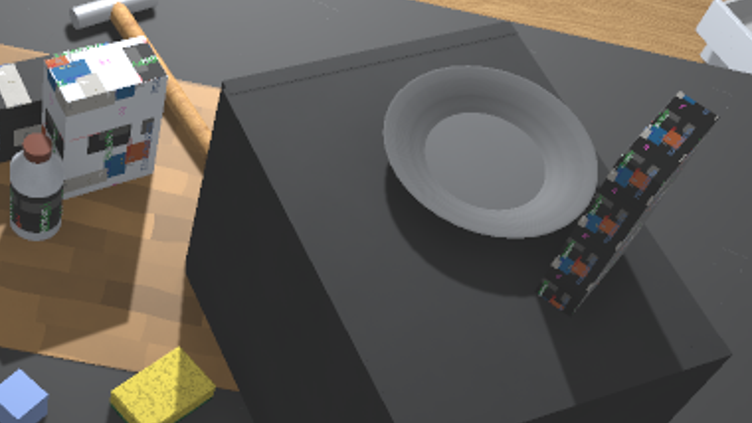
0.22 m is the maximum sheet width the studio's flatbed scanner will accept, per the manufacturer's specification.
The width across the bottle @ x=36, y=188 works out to 0.05 m.
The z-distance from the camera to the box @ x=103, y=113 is 1.35 m.
